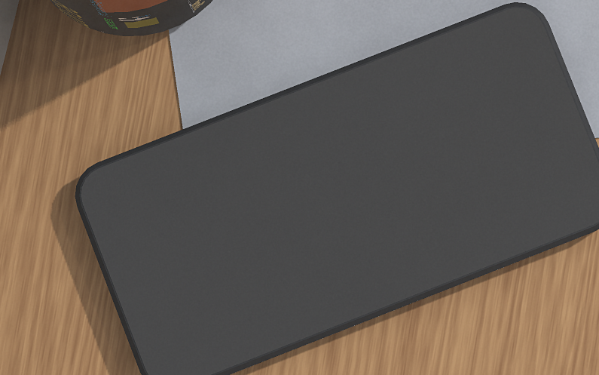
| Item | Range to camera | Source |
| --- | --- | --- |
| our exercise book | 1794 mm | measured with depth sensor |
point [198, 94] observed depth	633 mm
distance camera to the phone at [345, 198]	621 mm
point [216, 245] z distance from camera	621 mm
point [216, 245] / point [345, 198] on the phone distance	41 mm
